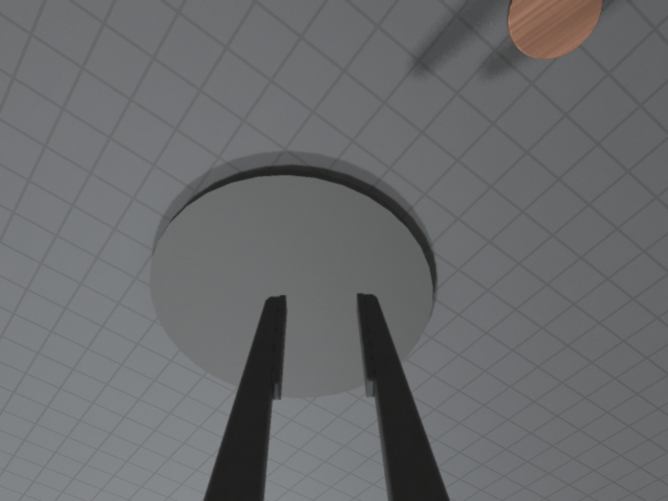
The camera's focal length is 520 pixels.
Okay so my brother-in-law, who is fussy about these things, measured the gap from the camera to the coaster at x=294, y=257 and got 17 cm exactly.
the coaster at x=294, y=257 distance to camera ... 17 cm
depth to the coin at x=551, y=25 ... 13.2 cm
